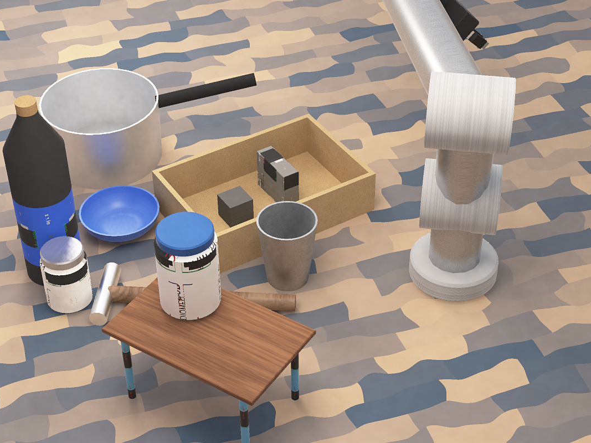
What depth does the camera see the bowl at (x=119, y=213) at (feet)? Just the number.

6.4

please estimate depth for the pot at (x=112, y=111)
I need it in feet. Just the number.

7

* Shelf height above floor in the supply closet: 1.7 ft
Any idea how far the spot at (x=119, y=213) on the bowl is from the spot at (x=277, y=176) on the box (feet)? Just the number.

0.9

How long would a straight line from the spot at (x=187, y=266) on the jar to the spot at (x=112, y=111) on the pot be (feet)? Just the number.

2.3

